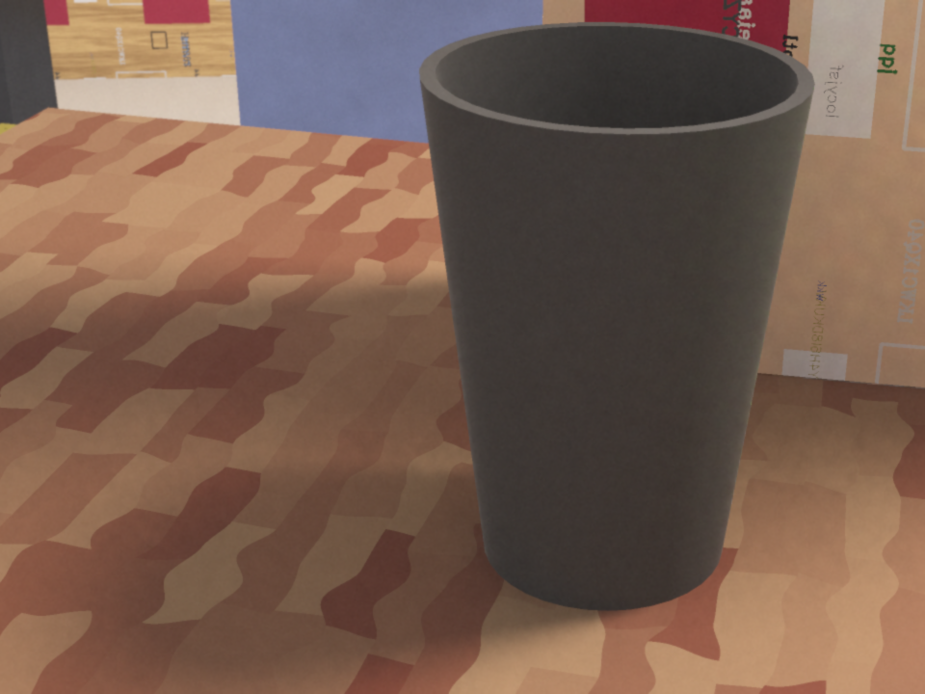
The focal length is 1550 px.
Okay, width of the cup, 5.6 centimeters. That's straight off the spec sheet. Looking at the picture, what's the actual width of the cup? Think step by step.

Physical span = 5.6 cm (as stated)
There's nothing to calculate: the width is 5.6 cm.
